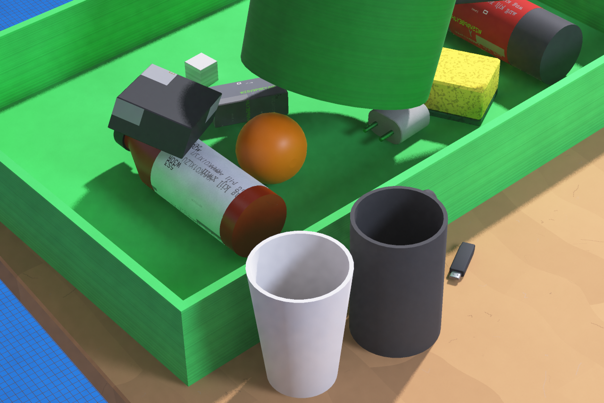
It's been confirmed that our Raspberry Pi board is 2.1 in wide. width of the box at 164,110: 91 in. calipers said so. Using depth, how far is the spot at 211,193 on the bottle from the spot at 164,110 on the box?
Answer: About 3 in, straight-line.
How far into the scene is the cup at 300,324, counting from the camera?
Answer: Around 37.2 in.
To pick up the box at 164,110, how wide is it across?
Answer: It looks closer to 3.1 in, so I'd double-check that 91 in.
